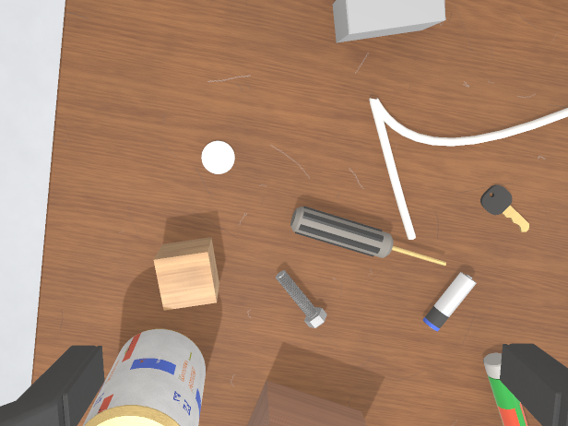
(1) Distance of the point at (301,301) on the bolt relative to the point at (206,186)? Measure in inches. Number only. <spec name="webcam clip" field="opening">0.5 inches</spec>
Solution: 4.6
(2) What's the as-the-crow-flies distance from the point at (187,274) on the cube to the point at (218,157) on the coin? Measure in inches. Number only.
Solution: 3.6
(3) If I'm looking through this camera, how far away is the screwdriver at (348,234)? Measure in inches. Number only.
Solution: 14.2
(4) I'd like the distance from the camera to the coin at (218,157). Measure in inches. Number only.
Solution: 14.1
